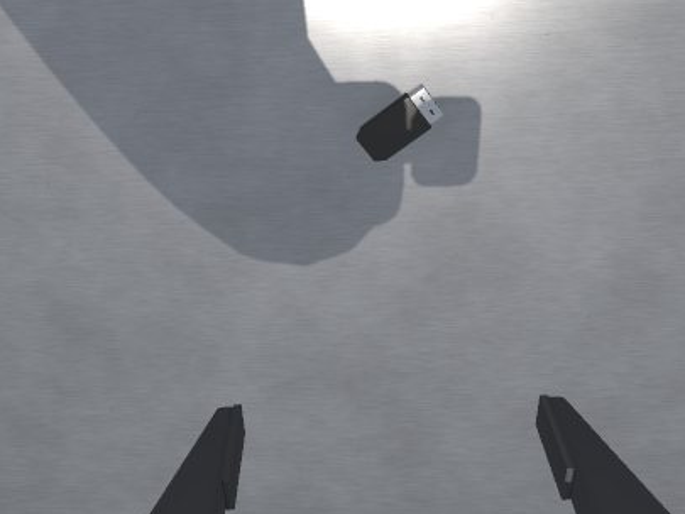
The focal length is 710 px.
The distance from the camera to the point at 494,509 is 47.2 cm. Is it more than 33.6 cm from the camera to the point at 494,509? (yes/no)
yes
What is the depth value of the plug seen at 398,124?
around 32.8 cm
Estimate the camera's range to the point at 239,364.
around 41 cm
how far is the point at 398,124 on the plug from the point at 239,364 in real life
around 17.2 cm
